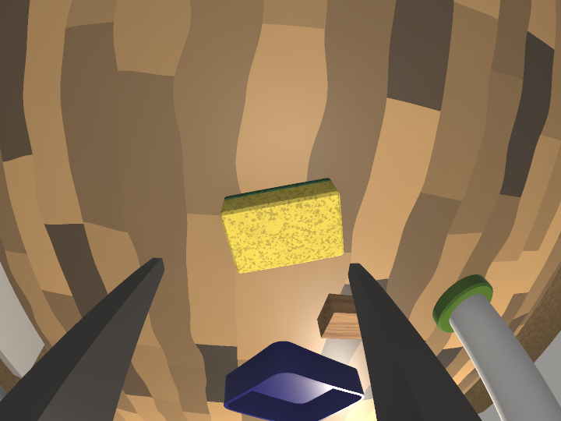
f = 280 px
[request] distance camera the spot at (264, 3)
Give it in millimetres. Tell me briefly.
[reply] That's 161 millimeters.
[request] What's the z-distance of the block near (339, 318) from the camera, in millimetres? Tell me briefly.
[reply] I'd say 261 millimeters.
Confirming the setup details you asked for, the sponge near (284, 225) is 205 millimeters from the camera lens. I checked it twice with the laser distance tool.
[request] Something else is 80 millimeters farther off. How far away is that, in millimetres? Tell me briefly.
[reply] Going by the figure you gave, it's 285 millimeters.
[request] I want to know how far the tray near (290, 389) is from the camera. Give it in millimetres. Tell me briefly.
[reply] 365 millimeters from the camera.
